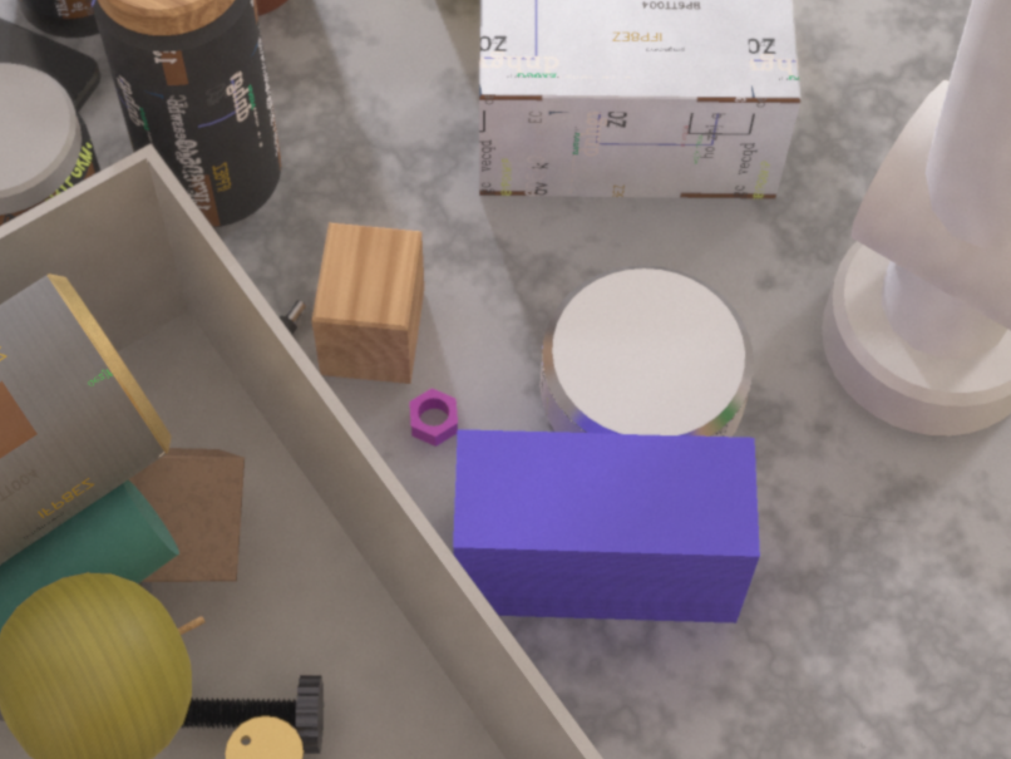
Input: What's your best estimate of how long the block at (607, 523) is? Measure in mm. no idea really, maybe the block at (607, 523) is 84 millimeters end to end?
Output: 110 millimeters.
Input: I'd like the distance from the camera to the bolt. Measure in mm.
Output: 699 millimeters.
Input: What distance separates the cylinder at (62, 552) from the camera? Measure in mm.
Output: 646 millimeters.
